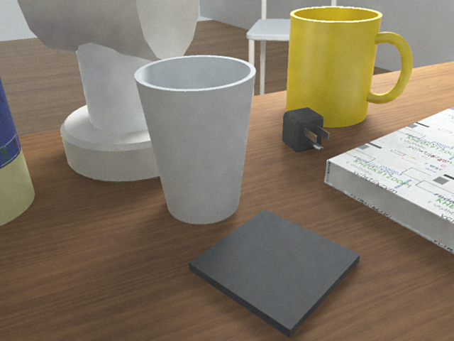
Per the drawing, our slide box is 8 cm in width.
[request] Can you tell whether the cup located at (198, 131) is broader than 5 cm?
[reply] Yes.
